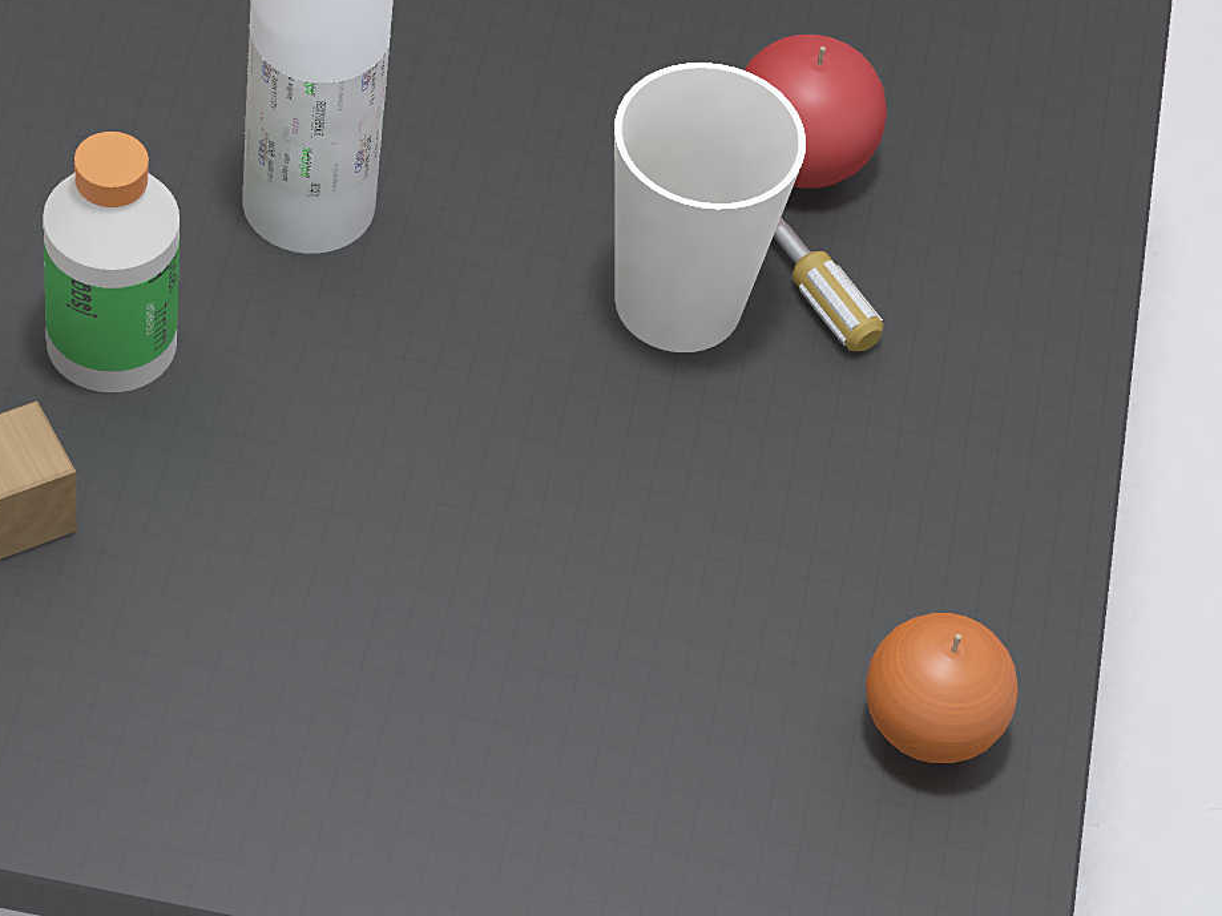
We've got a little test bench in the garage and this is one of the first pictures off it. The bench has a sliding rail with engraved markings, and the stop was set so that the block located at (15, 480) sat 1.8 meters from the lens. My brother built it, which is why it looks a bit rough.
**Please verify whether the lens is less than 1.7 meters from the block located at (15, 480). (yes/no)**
no

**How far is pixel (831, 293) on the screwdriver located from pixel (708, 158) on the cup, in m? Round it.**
0.1 meters

